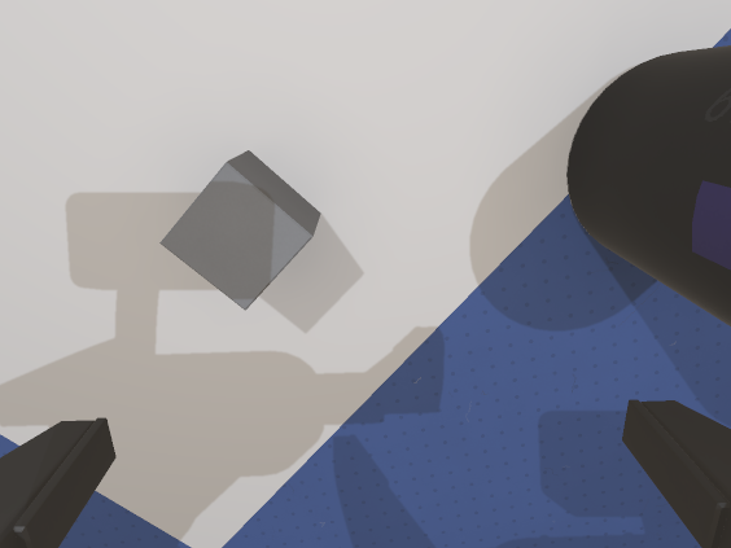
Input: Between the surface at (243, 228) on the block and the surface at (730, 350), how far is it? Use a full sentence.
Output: Measured in 3D, the distance from the surface at (243, 228) on the block to the surface at (730, 350) is 20.6cm.
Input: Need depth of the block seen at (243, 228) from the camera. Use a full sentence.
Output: Relative to the camera, the block seen at (243, 228) sits at a depth of 16.4cm.
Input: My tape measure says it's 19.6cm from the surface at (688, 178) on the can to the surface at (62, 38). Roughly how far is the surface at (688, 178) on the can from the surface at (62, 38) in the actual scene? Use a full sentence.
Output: Between the surface at (688, 178) on the can and the surface at (62, 38), the distance is 19.6cm.
